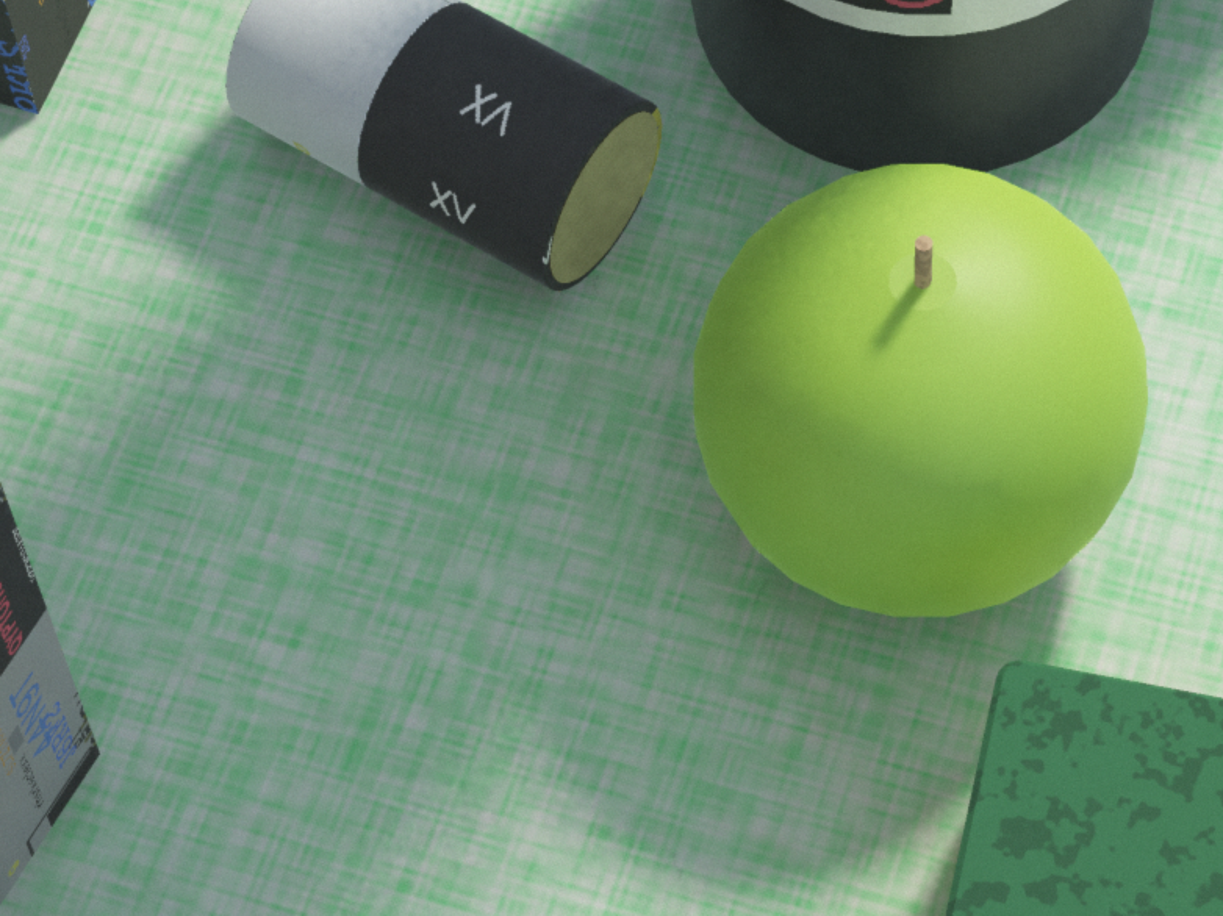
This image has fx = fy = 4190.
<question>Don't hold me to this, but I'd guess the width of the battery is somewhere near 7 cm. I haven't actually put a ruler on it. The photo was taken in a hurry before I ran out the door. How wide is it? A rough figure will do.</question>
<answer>3 cm.</answer>
